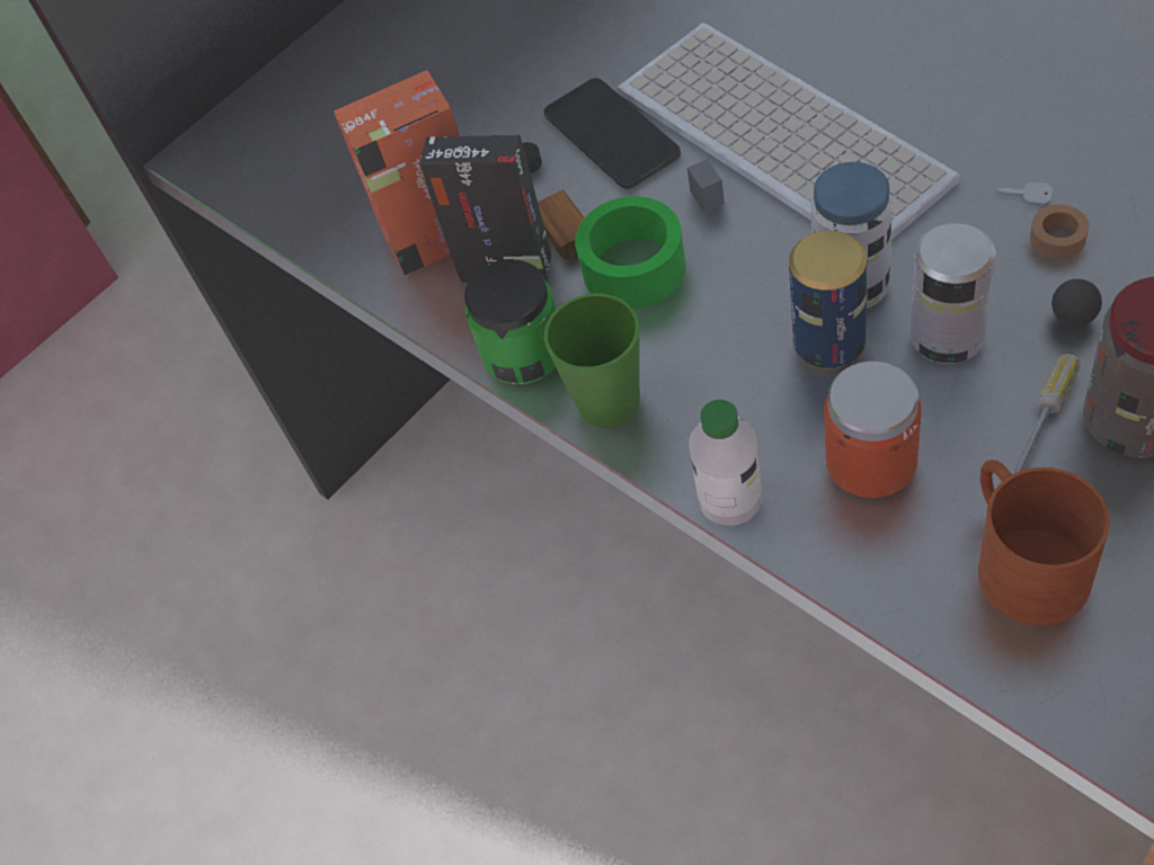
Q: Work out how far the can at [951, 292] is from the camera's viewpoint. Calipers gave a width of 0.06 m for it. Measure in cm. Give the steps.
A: Actual size = 6.0 cm (your figure)
Endpoints: (913, 291), (990, 295)
Apparent size = √((990 - 913)² + (295 - 291)²) = 77 px
Focal length ≈ 1420 px
Distance from the camera = focal length × actual size / apparent size = 1420 × 6.0 / 77 = 110.6 cm
